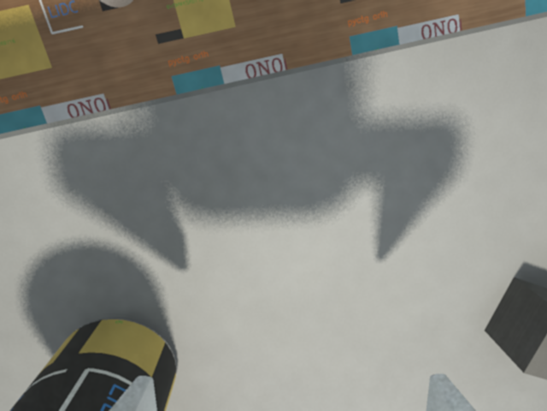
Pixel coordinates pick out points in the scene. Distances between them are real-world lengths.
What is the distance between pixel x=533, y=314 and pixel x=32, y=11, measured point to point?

Around 38 inches

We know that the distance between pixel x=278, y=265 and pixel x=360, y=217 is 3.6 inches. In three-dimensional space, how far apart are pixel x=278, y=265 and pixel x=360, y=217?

3.6 inches

